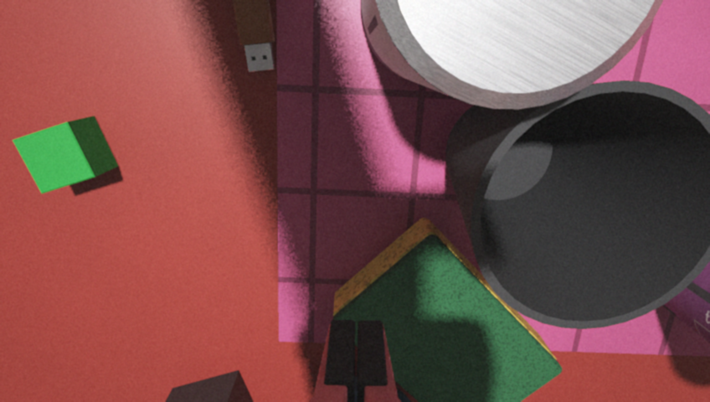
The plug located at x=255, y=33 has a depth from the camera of 20 cm.
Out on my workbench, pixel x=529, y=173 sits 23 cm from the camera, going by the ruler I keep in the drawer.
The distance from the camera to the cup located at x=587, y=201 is 20 cm.
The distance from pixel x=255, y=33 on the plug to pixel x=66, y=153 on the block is 10 cm.
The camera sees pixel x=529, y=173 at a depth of 23 cm.
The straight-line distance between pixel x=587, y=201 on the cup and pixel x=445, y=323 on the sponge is 9 cm.
